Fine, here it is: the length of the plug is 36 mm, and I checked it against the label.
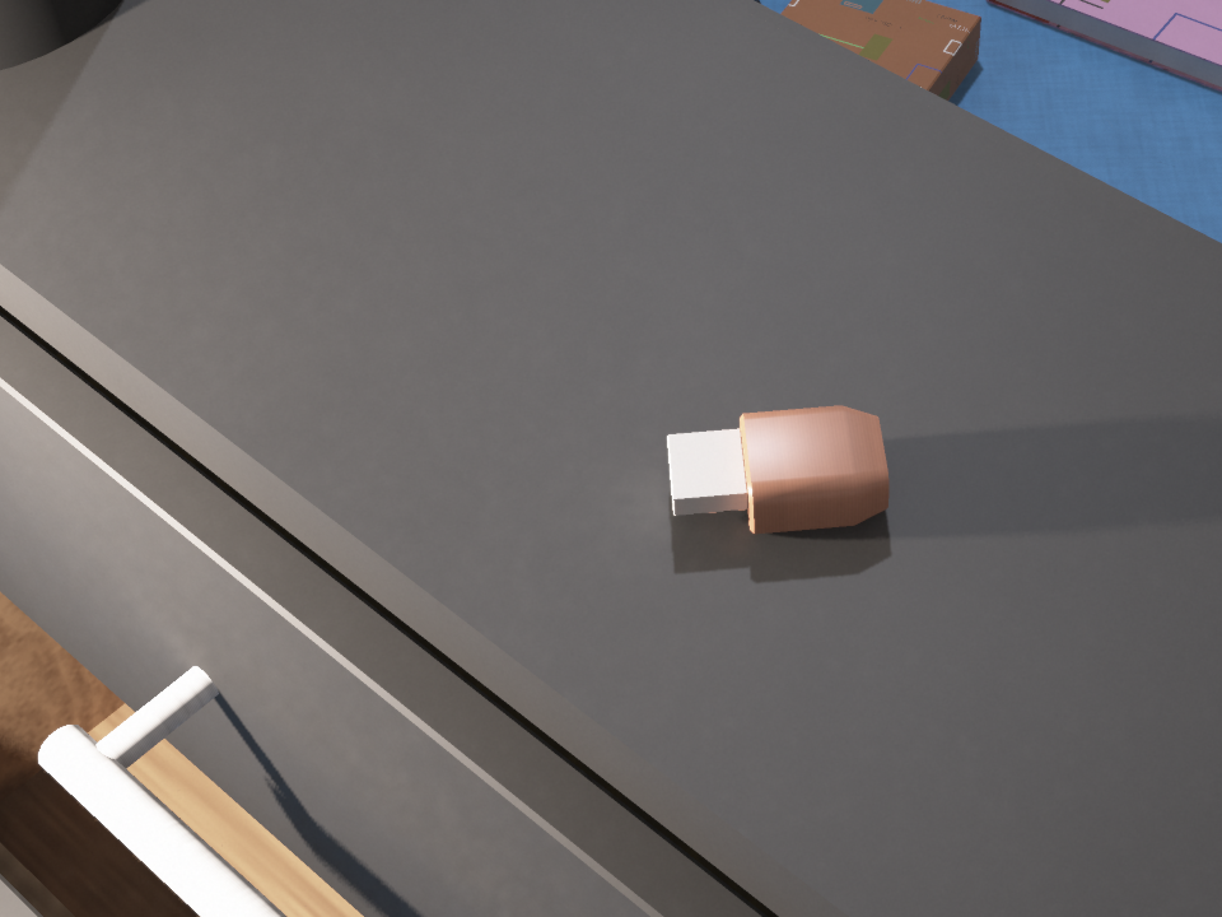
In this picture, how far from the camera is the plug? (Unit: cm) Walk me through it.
Real size = 3.6 cm (given)
Edge pixels: (671, 480), (886, 462)
Size in the image = sqrt((886 - 671)**2 + (480 - 462)**2) = 216 px
Focal length ~ 1940 px
Depth = focal length * real size / size in the image = 1940 * 3.6 / 216 = 32.3 cm
